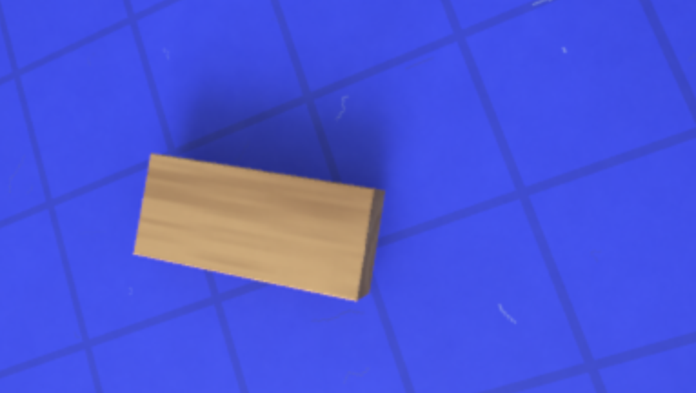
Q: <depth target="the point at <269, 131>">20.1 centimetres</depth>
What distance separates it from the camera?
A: The camera is 20.1 centimetres from the point at <269, 131>.
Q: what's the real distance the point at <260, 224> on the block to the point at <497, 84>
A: 7.7 centimetres
